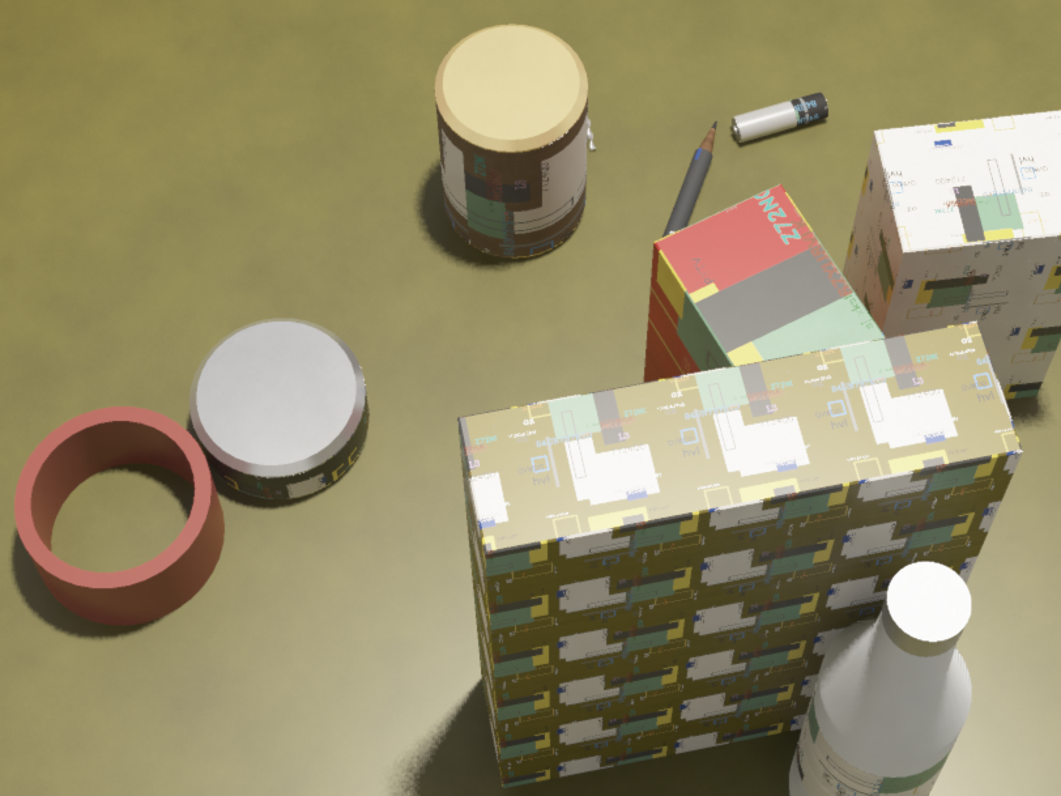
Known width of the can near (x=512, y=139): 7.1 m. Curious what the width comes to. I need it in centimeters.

It looks closer to 7.1 centimetres, so I'd double-check that 7.1 m.

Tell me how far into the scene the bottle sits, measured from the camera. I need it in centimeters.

83.7 centimetres.

